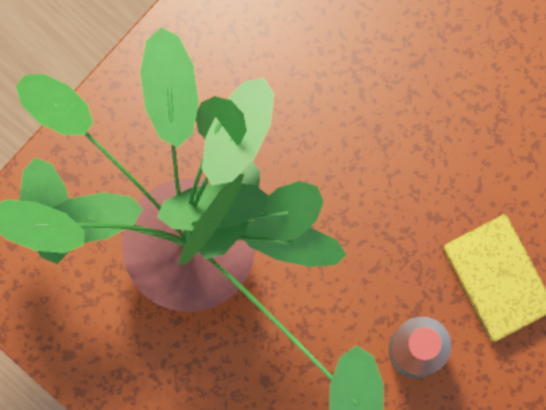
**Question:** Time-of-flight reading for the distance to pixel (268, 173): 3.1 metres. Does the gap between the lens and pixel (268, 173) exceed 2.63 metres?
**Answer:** yep

